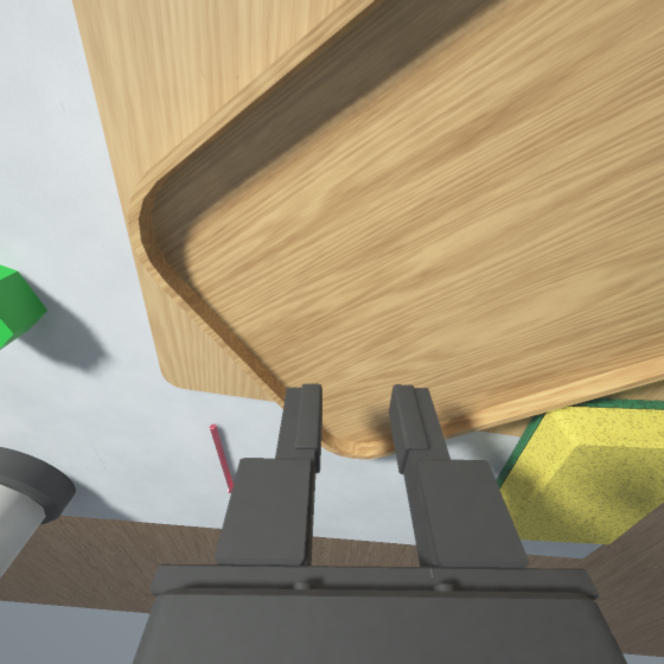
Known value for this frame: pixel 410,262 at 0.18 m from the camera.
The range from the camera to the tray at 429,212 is 0.163 m.
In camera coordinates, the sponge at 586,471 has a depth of 0.228 m.
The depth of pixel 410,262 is 0.18 m.
